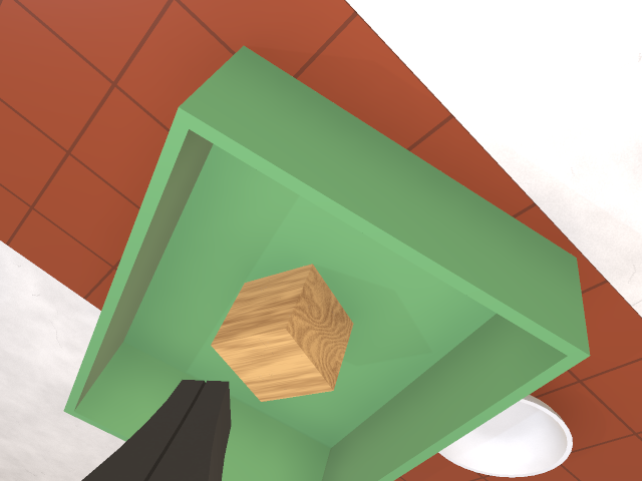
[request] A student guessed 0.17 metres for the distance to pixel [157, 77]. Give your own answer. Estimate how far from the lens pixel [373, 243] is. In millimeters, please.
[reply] 290
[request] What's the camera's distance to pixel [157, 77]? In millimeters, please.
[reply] 266
